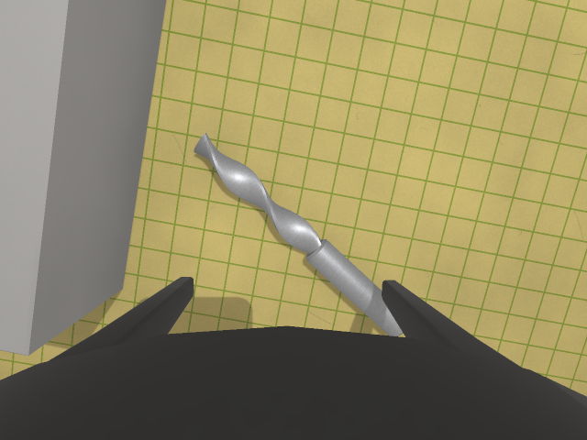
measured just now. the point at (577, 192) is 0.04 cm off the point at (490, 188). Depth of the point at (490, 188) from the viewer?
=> Estimated at 0.157 meters.
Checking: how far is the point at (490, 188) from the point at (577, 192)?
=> I think there's been a mix-up: it looks like 0.04 meters, not 0.04 cm.
